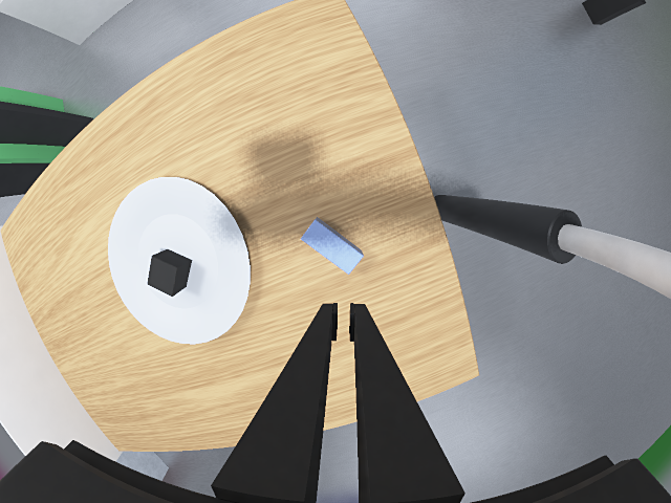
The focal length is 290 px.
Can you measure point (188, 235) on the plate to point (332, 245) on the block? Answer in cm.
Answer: 21.4
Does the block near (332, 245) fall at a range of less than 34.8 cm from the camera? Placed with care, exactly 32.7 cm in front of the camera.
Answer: Yes
